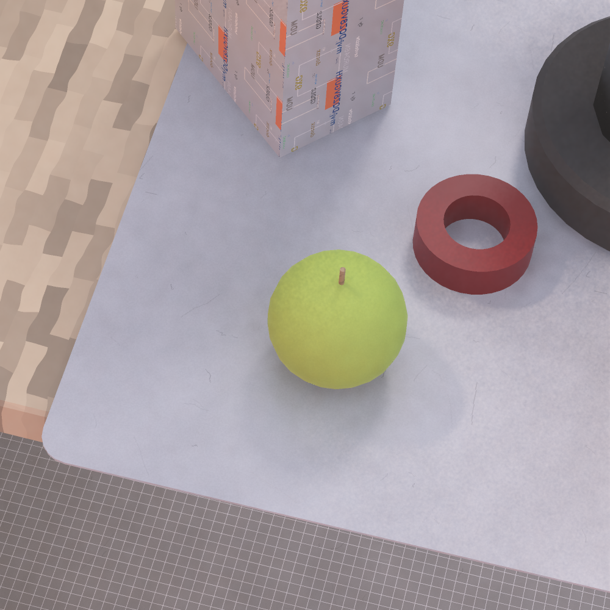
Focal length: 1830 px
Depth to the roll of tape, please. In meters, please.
The camera sees the roll of tape at a depth of 0.857 m.
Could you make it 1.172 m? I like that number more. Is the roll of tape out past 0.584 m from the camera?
Yes.
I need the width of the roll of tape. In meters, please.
For the roll of tape, the width is 0.057 m.
